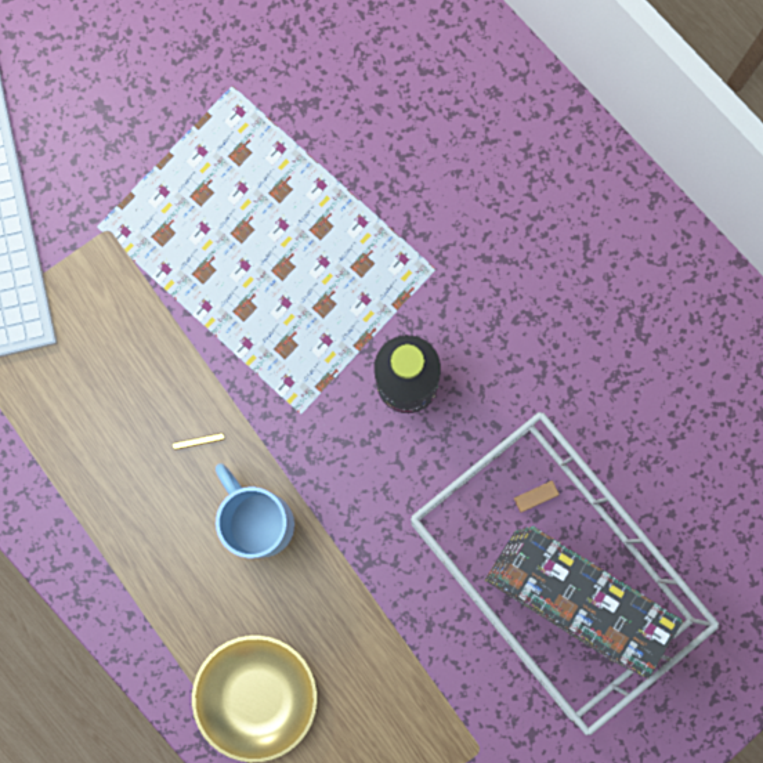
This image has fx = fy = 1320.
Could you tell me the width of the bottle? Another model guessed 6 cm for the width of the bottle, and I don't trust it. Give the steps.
Depth: about 126.9 cm
Opposite edges: (375, 373), (440, 373)
Apparent size = 440 - 375 = 65 px
Real size = depth * apparent size / focal length = 126.9 * 65 / 1320 = 6.2 cm
